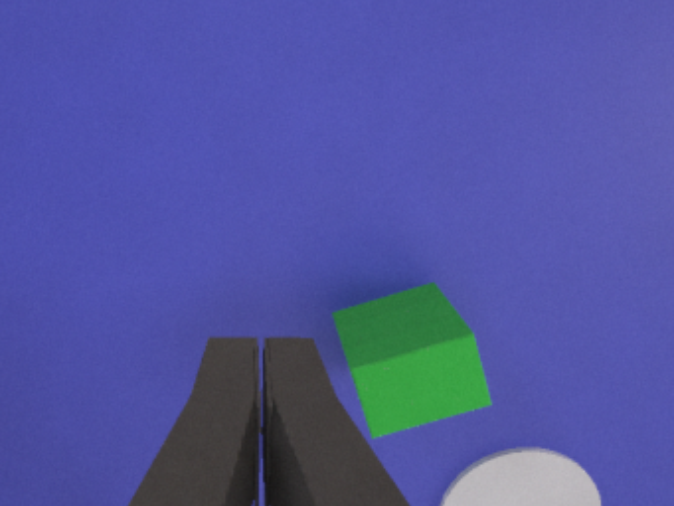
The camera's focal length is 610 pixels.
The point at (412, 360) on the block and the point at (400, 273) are 6.7 centimeters apart.
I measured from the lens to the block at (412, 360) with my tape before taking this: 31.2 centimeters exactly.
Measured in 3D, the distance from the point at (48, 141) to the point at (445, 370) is 24 centimeters.
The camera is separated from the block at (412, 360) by 31.2 centimeters.
